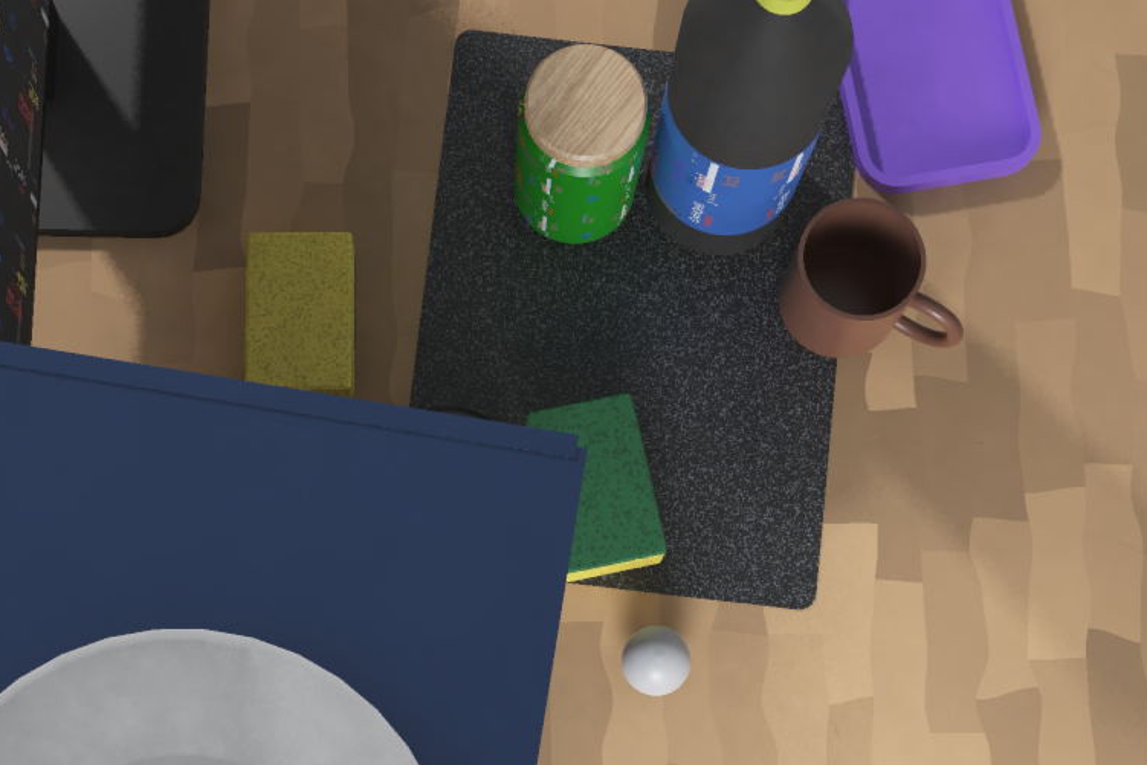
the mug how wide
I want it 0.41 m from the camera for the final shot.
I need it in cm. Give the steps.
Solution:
Distance from the camera ≈ 132.4 cm
Opposite edges: (781, 284), (924, 270)
Size in pixels = √((924 - 781)² + (284 - 270)²) = 144 px
Focal length ≈ 2310 px
Real size = distance from the camera × size in pixels / focal length = 132.4 × 144 / 2310 = 8.3 cm
